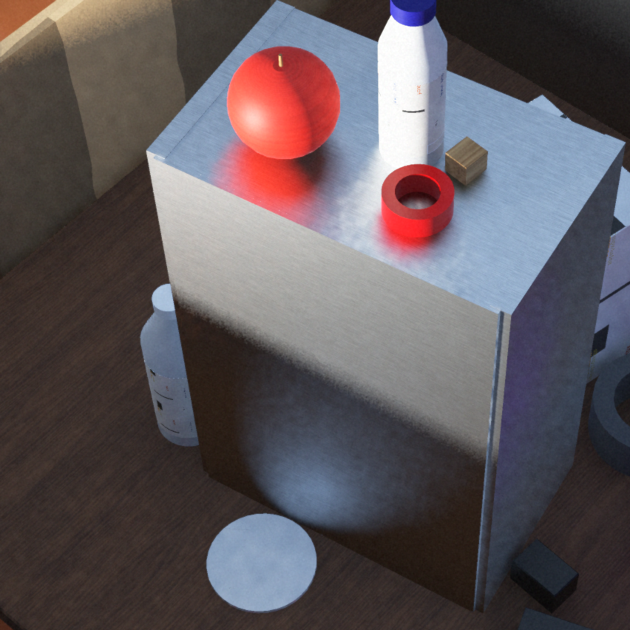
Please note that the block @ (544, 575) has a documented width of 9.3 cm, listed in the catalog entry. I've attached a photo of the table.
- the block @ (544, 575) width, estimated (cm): 9.3
